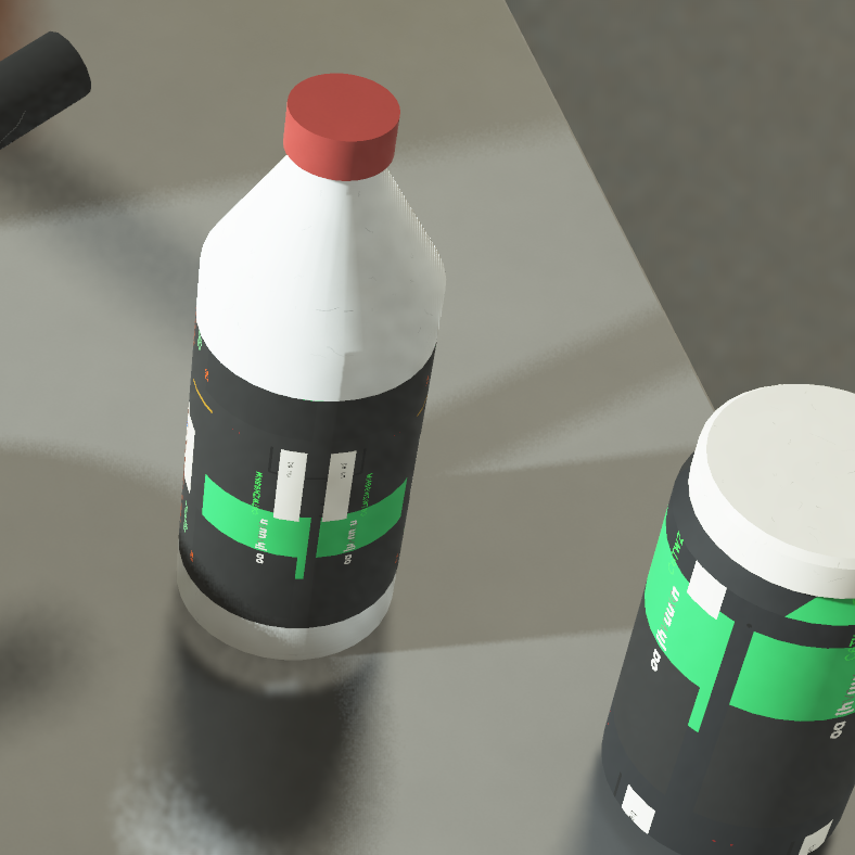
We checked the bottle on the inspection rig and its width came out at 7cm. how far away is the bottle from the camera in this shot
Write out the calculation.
Physical span = 7.0 cm (your figure)
Edges: (193, 356), (429, 376)
Apparent span = sqrt((429 - 193)^2 + (376 - 356)^2) = 237 px
Focal length: about 2330 px
Depth = focal length * physical span / apparent span = 2330 * 7.0 / 237 = 68.8 cm
